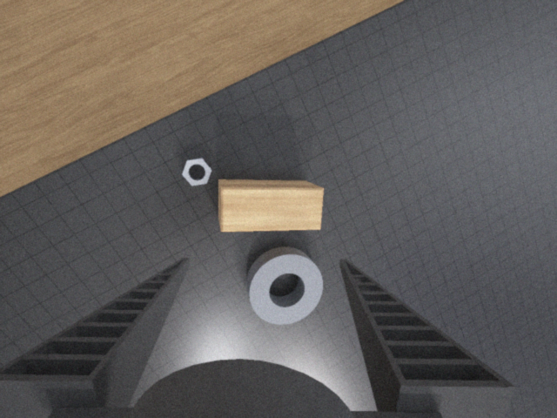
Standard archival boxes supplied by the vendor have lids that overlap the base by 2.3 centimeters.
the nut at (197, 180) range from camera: 23.2 centimeters
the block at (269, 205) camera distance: 21.5 centimeters
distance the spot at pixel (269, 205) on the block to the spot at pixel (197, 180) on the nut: 6.1 centimeters
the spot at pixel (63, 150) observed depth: 94.6 centimeters
